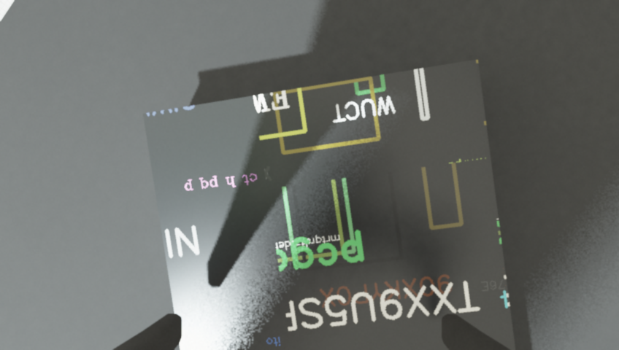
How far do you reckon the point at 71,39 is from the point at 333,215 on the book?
14.2 cm
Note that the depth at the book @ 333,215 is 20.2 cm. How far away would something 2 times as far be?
40.4 cm
